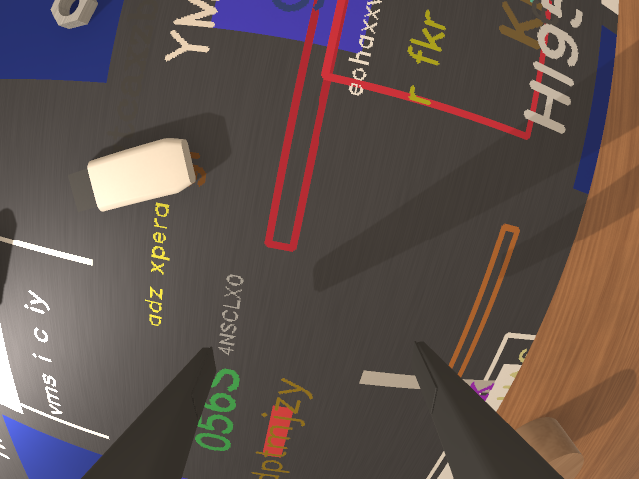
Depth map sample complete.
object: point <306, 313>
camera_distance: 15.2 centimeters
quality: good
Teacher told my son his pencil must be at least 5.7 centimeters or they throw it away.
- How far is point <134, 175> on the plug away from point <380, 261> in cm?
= 9.9
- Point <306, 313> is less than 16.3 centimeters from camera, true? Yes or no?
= yes
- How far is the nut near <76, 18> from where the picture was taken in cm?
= 10.3
